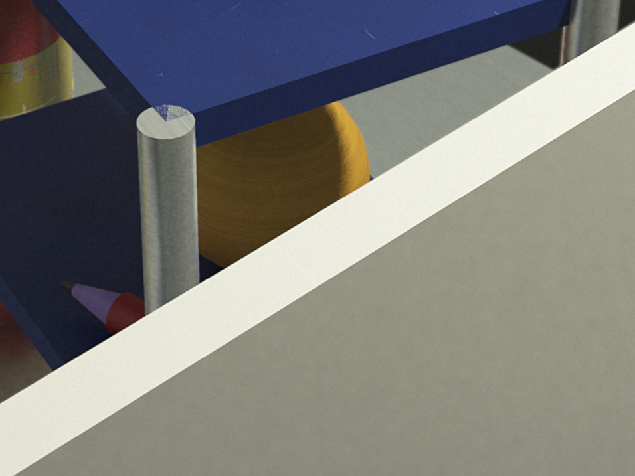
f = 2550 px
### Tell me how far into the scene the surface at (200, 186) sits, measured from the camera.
93.5 centimetres

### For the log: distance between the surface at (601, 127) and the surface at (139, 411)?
16.1 centimetres

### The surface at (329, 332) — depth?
61.8 centimetres

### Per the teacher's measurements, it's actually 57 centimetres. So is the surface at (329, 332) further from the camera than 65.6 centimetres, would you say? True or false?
False

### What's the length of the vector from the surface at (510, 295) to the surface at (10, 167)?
36.8 centimetres

